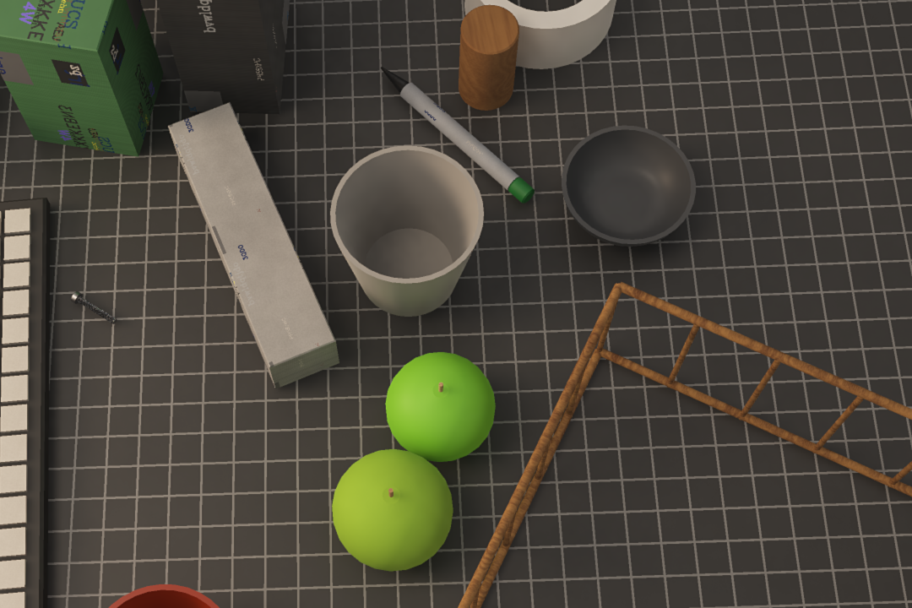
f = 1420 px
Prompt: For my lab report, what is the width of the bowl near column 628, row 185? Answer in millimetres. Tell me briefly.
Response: My estimate is 83 millimeters.

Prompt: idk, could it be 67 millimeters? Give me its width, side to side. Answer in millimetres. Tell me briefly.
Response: 83 millimeters, roughly.

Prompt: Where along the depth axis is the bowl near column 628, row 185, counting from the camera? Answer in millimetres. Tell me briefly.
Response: Estimated at 914 millimeters.

